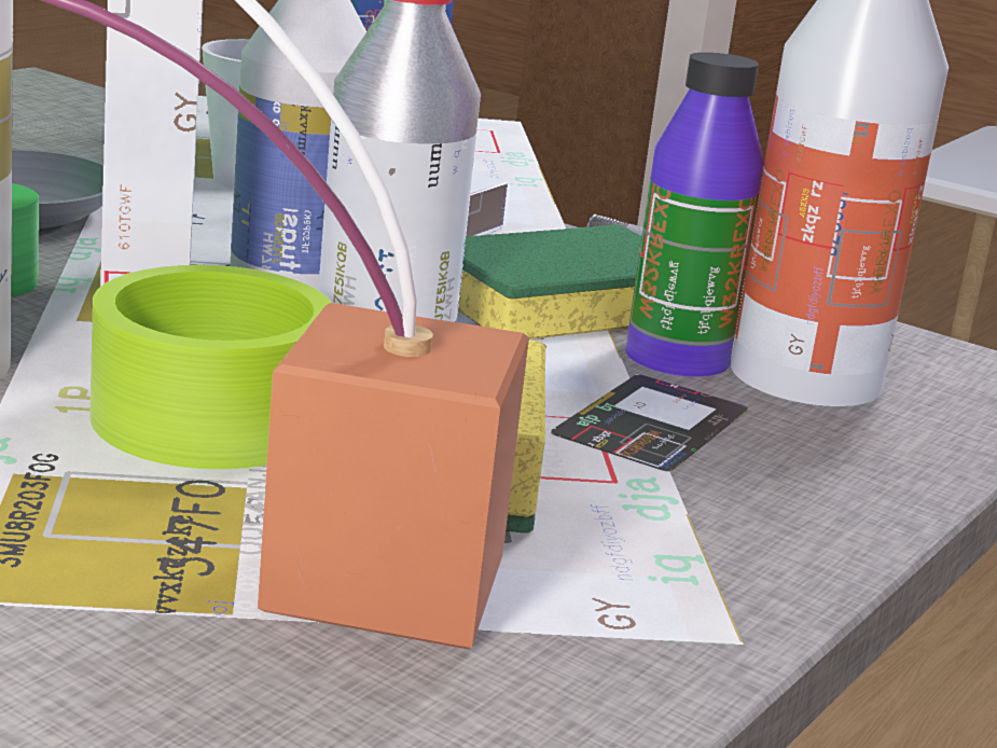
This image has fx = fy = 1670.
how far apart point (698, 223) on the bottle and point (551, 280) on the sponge 8cm
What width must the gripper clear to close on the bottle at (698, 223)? 5cm
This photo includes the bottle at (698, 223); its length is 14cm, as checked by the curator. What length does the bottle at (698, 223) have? 14cm
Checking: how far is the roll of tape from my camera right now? 59cm
